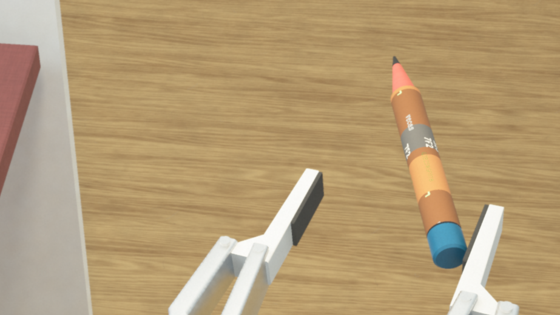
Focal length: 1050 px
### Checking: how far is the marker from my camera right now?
Somewhere near 0.445 metres.

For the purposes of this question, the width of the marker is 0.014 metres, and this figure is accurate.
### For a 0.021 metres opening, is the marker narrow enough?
yes

